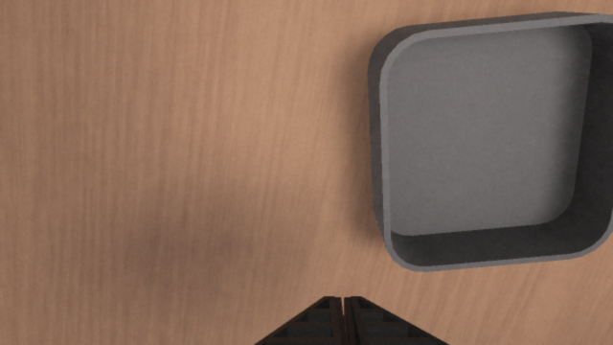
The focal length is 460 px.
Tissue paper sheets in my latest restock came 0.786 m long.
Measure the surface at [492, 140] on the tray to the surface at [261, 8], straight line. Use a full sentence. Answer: A straight line from the surface at [492, 140] on the tray to the surface at [261, 8] would be 0.118 m long.
